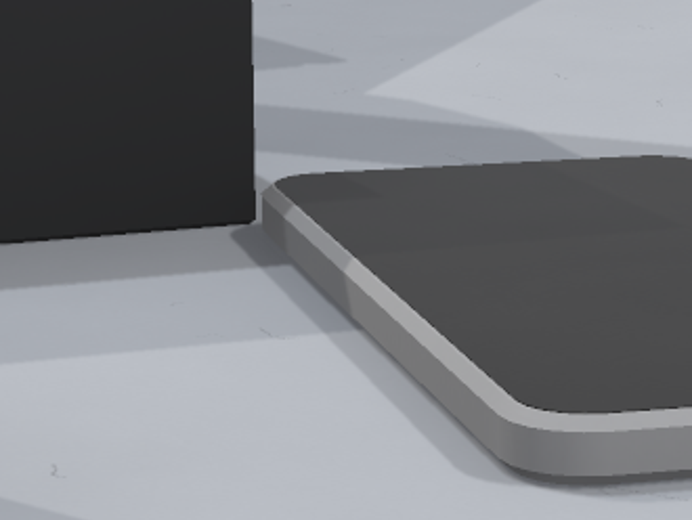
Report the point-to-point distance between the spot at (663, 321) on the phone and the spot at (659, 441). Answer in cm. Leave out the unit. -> 4.3
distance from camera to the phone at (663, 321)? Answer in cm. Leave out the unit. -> 39.5
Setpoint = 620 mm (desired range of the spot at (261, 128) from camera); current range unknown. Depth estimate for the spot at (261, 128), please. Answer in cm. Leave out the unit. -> 57.6
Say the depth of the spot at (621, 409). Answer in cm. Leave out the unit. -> 35.5
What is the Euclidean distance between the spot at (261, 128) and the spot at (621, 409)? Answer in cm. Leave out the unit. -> 22.8
